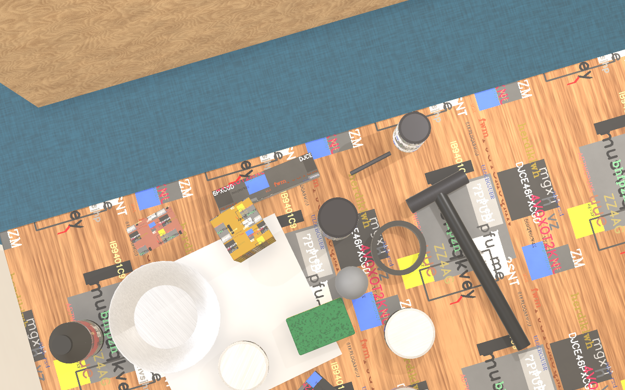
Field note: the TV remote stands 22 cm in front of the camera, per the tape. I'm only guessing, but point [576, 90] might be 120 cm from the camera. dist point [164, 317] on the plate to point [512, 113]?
69 cm
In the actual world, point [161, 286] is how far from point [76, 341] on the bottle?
21 cm
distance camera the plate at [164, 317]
201 cm
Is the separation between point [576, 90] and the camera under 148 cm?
No
